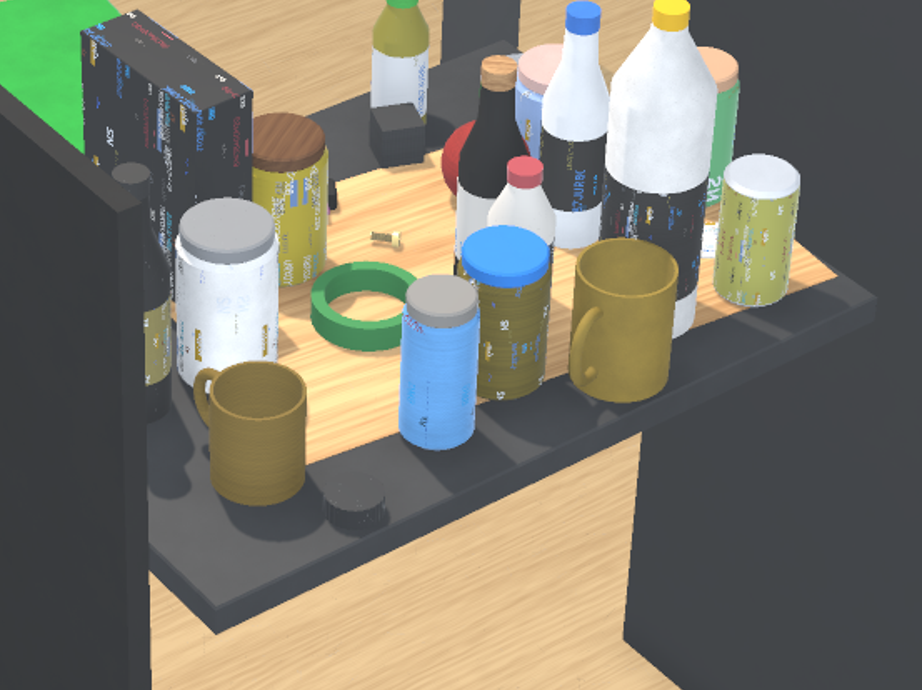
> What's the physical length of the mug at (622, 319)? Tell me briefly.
Looks like 0.14 metres.
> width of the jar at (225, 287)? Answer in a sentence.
I'd say 0.08 metres.
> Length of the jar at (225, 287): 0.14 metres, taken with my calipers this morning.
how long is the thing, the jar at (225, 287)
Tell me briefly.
According to the information above, 0.14 metres.
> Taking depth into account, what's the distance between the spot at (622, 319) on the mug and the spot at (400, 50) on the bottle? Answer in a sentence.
I get 0.44 metres.
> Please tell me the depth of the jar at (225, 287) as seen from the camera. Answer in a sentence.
That's 2.65 metres.
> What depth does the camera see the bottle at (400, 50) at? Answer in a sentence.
That's 3 metres.
